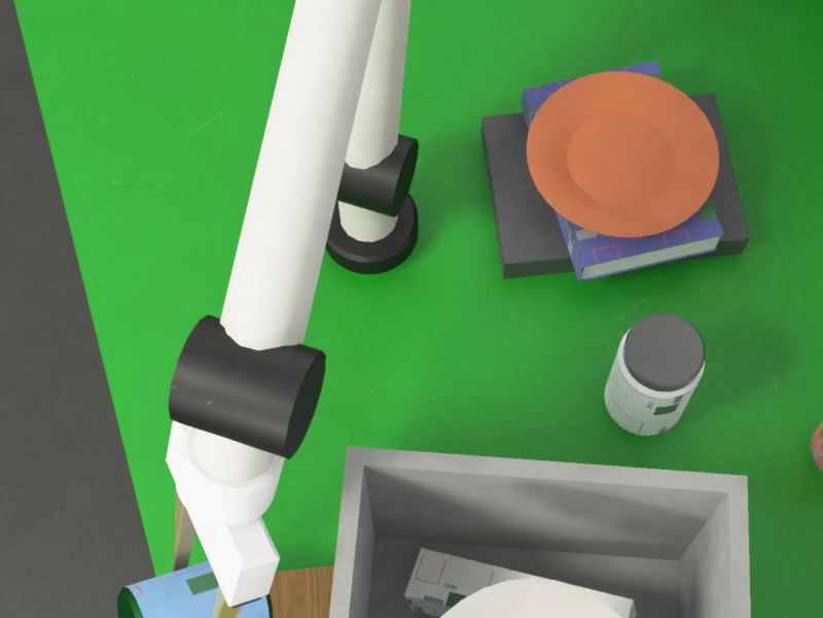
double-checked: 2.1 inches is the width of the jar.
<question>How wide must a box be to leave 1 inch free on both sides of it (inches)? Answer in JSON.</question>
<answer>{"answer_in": 4.1}</answer>
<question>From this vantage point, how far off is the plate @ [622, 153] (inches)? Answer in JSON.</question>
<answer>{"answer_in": 37}</answer>
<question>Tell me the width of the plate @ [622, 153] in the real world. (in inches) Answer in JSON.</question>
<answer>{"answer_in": 5.3}</answer>
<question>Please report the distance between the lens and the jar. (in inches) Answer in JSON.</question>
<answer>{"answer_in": 32.6}</answer>
